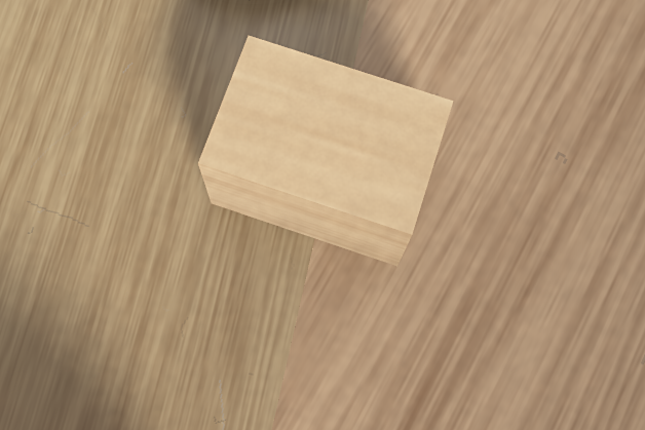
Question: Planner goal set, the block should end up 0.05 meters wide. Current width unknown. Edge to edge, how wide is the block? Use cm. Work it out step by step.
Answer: Depth ≈ 21.8 cm
Opposite edges: (218, 114), (427, 184)
Size in the image = √((427 - 218)² + (184 - 114)²) = 220 px
Focal length ≈ 1070 px
Actual size = depth · size in the image / focal length = 21.8 · 220 / 1070 = 4.5 cm
